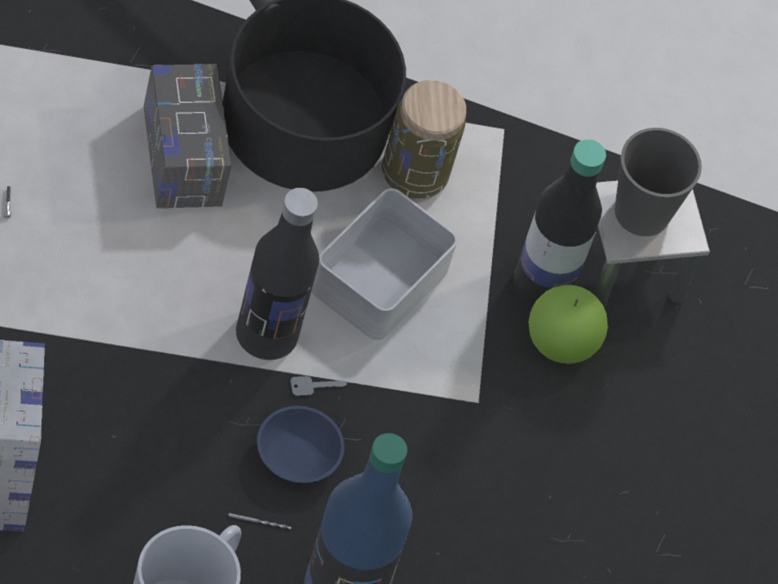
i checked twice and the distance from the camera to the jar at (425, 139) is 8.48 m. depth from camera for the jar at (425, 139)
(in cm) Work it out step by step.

Depth = 848.0 cm (your figure)
There's nothing to calculate: the depth is 848.0 cm.
